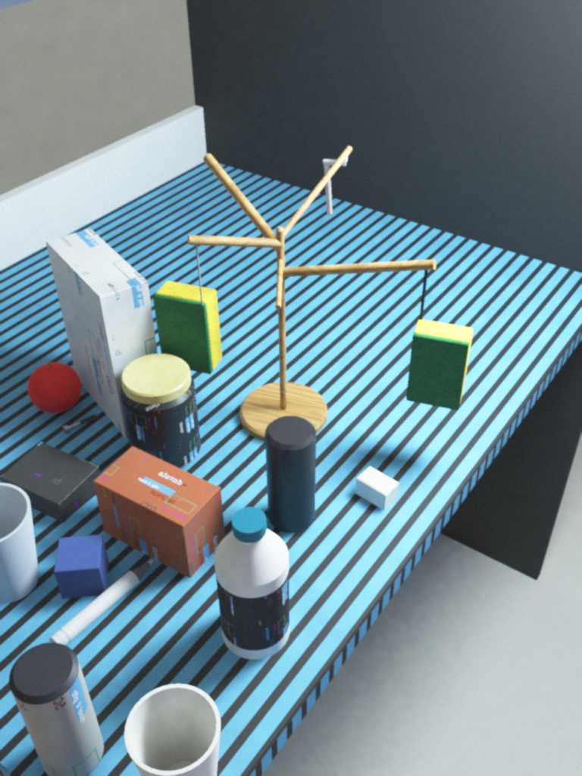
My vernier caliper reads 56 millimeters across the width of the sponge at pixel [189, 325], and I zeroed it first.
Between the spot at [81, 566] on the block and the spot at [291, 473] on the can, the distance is 180 millimeters.
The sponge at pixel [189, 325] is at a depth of 735 millimeters.
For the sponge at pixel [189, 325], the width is 56 millimeters.
